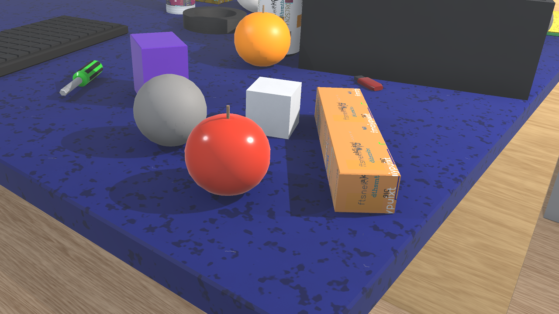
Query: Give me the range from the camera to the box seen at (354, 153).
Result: Roughly 41.3 centimeters.
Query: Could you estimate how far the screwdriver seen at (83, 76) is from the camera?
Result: Somewhere near 60.7 centimeters.
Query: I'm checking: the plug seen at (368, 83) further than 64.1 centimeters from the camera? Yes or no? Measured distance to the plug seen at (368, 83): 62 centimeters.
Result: no
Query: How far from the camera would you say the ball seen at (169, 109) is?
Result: Depth: 42 centimeters.
